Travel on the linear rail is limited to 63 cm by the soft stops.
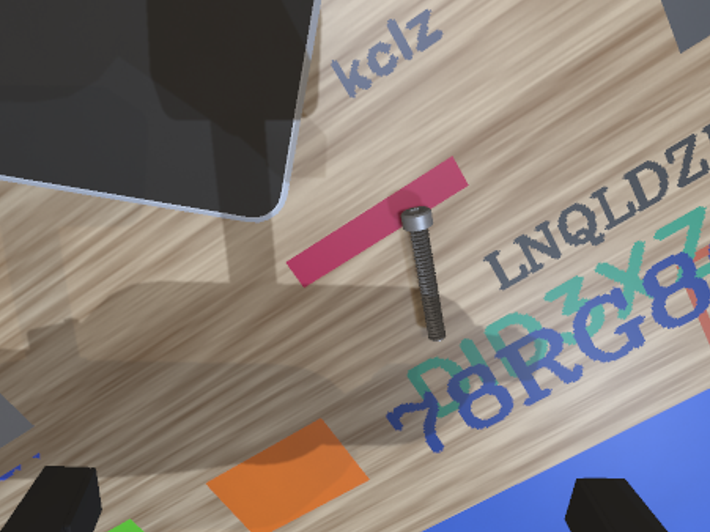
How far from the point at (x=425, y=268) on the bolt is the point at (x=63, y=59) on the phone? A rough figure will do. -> As the crow flies, the point at (x=63, y=59) on the phone to the point at (x=425, y=268) on the bolt is 12 cm.
